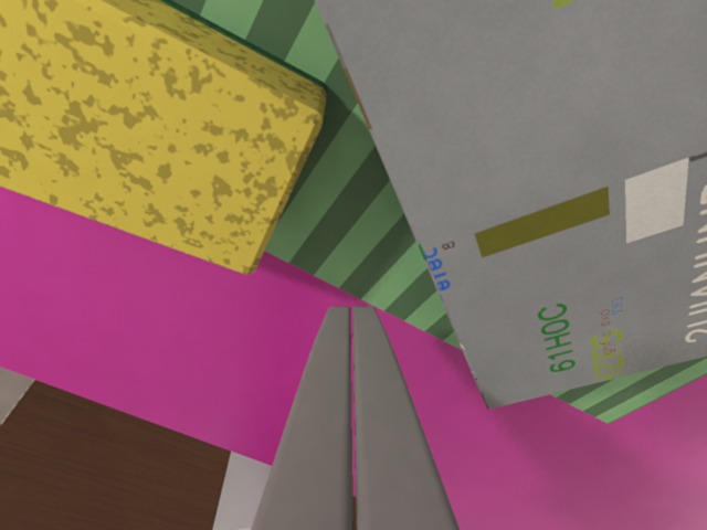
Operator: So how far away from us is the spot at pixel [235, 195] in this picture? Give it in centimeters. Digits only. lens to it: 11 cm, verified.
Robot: 11
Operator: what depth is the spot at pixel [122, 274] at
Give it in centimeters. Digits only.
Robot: 17
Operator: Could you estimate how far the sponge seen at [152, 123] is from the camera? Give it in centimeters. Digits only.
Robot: 9.7
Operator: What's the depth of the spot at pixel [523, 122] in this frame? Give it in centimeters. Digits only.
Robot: 8.5
